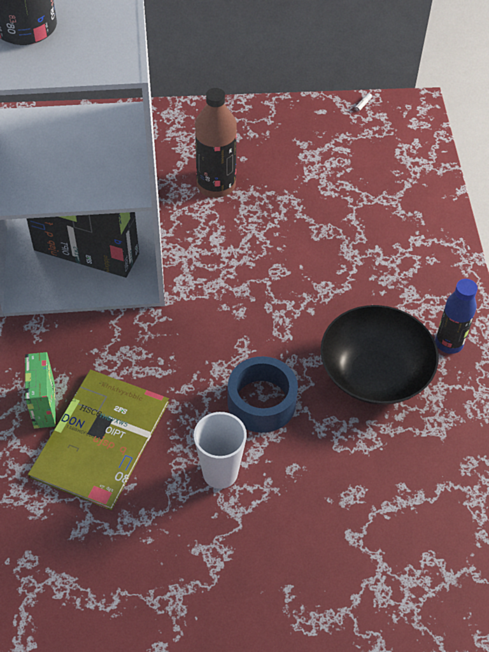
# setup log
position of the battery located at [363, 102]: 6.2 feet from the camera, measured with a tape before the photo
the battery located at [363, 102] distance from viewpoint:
6.2 feet
